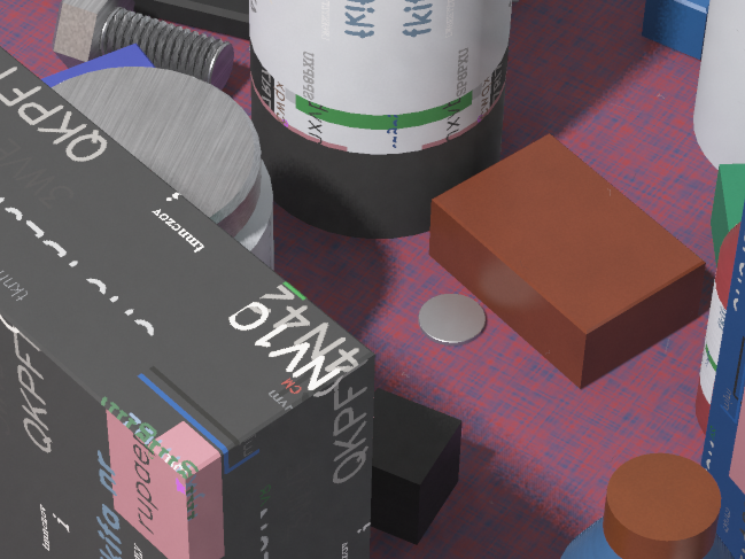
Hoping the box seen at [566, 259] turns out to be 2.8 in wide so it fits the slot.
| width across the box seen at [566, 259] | 2.3 in |
